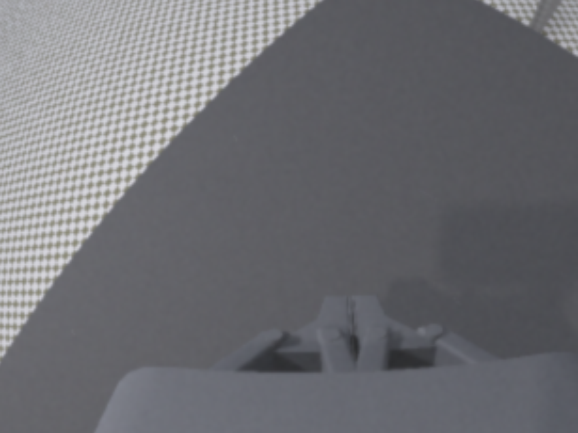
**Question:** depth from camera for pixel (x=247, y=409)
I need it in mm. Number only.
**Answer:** 66

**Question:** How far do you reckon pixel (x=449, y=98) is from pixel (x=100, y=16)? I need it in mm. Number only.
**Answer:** 1877

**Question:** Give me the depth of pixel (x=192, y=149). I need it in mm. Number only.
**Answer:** 256

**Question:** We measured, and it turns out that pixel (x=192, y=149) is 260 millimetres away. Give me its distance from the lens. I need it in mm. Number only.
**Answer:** 260

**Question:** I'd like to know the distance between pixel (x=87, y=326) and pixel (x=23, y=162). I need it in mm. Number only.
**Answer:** 1537

